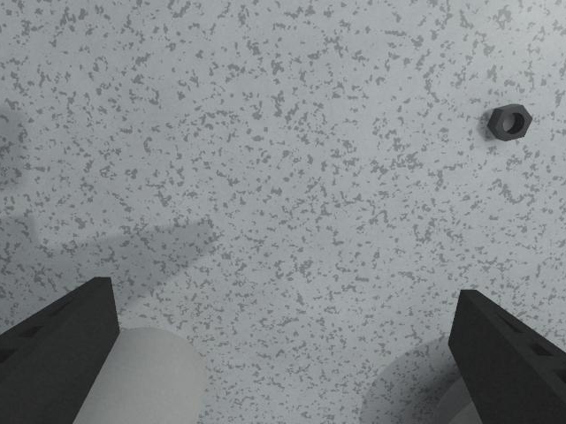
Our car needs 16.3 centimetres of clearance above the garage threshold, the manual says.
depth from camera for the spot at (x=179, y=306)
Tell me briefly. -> 23.3 centimetres.
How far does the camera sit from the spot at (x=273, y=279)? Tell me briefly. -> About 22.7 centimetres.
